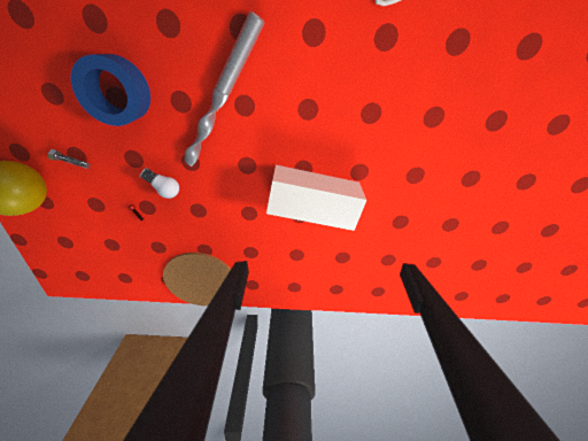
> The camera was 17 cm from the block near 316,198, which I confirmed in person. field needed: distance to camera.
It's 17 cm away.
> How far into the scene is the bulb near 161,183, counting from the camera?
The depth is 18.2 cm.
